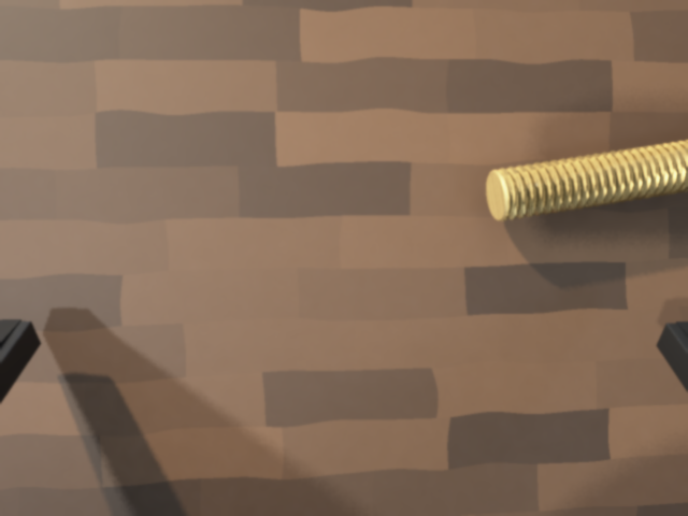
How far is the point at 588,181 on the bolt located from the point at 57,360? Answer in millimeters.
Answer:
104
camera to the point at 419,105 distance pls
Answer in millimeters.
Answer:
106
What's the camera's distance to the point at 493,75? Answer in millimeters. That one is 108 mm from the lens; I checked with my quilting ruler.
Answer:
108
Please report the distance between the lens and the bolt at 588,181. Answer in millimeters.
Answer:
97
